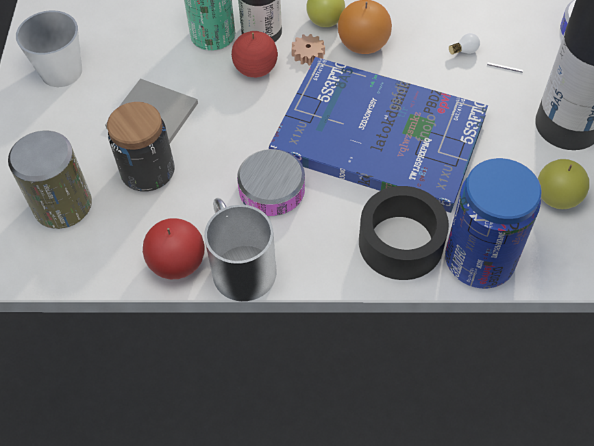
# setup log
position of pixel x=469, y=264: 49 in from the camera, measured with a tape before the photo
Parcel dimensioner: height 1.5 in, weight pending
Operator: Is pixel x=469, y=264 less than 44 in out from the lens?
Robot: no
